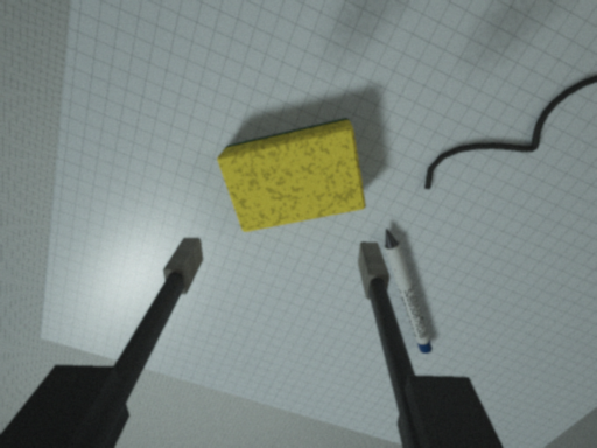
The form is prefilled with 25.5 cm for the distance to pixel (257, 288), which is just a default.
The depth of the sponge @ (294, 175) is 22.9 cm.
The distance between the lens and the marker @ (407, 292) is 29 cm.
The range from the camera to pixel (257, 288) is 30.8 cm.
